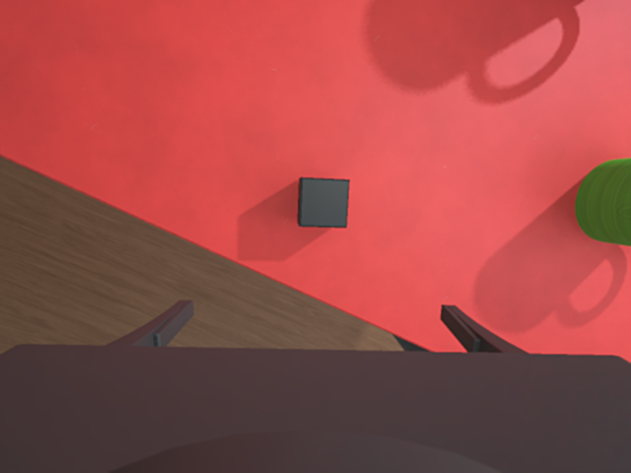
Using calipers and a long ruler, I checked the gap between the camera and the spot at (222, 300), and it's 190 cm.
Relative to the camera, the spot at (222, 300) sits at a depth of 190 cm.
